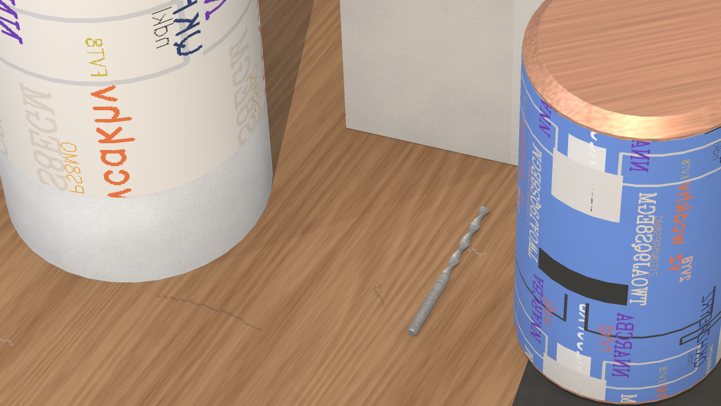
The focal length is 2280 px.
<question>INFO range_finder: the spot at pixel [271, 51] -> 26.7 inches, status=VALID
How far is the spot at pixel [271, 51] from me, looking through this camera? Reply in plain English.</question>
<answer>It's 26.7 inches away.</answer>
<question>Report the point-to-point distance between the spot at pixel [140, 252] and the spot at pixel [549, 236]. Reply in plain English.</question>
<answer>4.8 inches</answer>
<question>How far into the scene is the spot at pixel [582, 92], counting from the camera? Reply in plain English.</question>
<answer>20.2 inches from the camera.</answer>
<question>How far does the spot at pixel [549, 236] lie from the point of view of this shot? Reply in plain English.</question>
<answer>The camera is 21.6 inches from the spot at pixel [549, 236].</answer>
